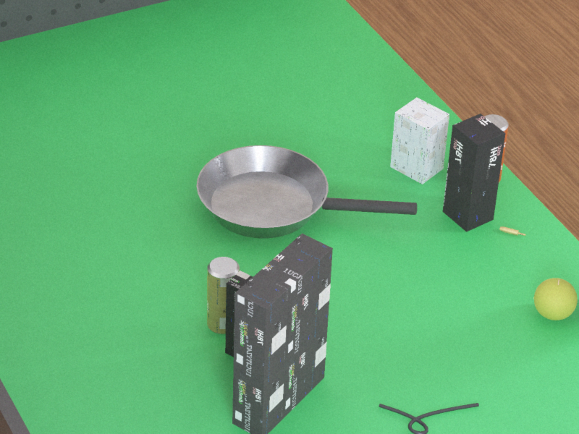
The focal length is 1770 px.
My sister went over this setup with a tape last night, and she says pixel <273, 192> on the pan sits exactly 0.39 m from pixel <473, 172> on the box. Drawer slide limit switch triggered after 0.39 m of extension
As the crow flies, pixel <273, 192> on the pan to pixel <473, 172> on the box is 0.39 m.
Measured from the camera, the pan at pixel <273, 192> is 3.31 m away.
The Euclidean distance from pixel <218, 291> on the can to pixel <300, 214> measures 0.37 m.
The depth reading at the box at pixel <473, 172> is 3.16 m.
